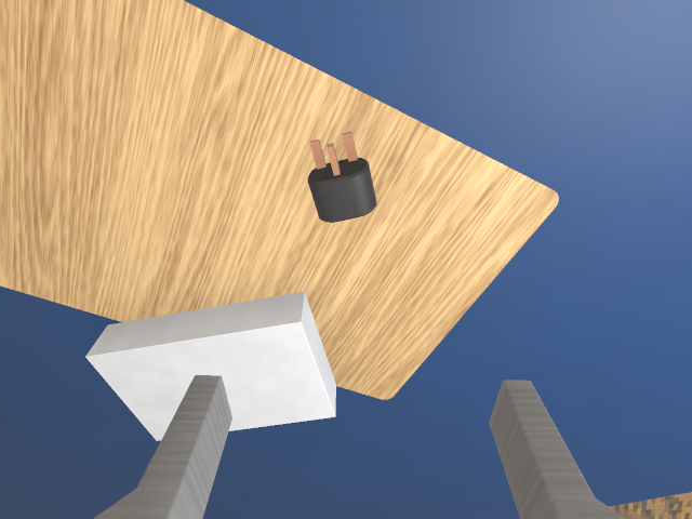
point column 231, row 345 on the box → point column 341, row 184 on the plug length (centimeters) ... 16.3
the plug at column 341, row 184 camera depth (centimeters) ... 24.5
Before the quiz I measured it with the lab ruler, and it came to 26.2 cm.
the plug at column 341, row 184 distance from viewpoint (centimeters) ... 26.2
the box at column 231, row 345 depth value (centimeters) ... 33.8
